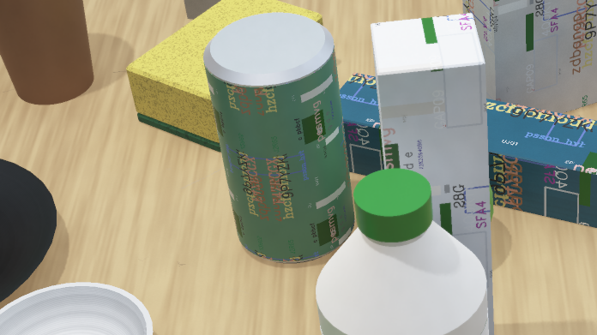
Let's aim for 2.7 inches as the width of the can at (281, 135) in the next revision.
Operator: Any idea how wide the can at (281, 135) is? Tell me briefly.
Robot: 2.5 inches
